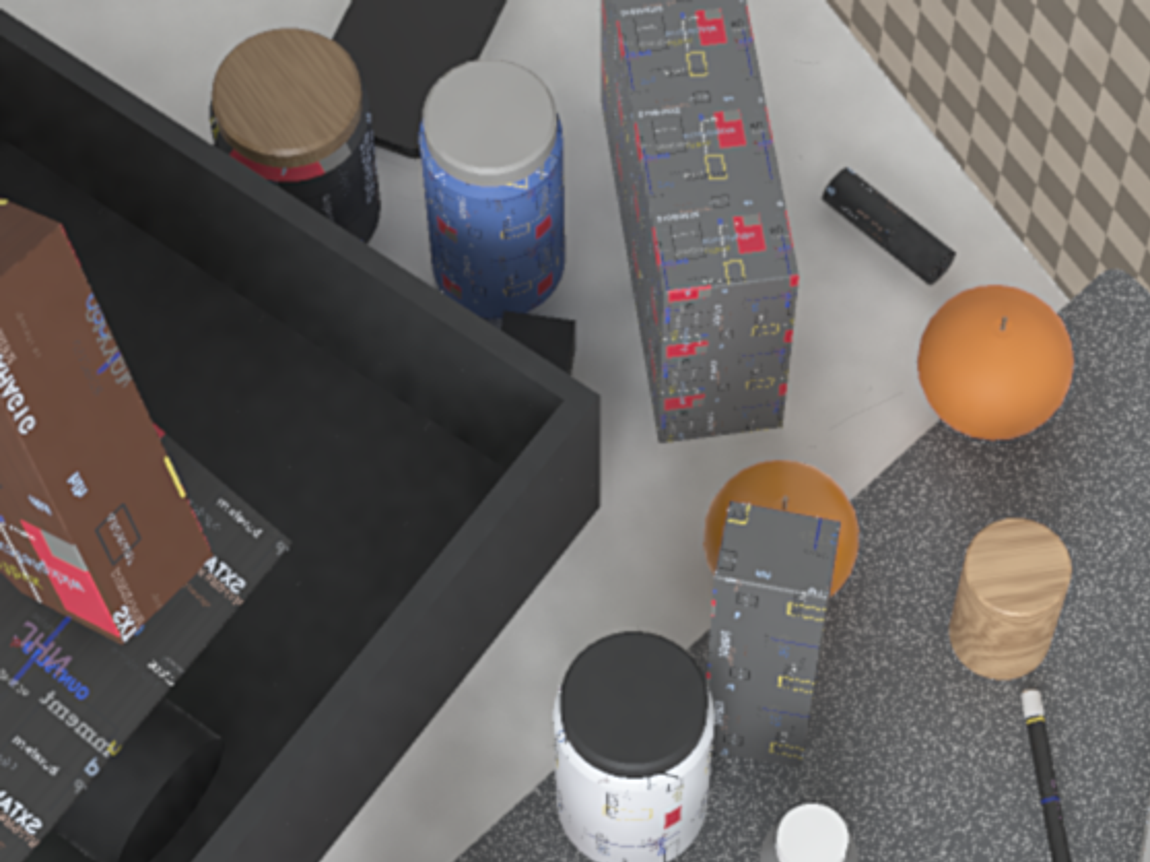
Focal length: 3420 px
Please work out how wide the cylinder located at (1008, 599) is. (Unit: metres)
0.05
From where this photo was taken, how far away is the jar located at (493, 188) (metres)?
1.55
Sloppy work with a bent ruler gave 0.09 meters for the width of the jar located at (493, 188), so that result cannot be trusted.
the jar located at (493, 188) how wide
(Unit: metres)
0.06
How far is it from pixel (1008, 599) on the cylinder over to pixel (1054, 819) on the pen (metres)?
0.11
